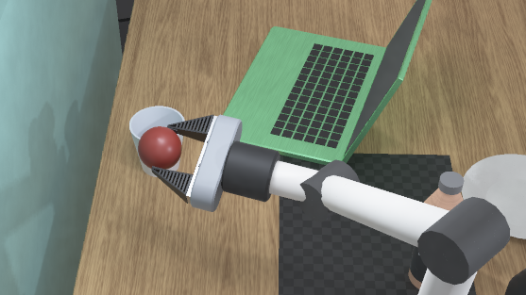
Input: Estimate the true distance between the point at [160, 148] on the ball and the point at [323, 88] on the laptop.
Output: approx. 51.3 centimetres
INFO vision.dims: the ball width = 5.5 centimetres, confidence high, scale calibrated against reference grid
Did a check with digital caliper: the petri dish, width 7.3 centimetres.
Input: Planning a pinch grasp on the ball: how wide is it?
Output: 5.5 centimetres
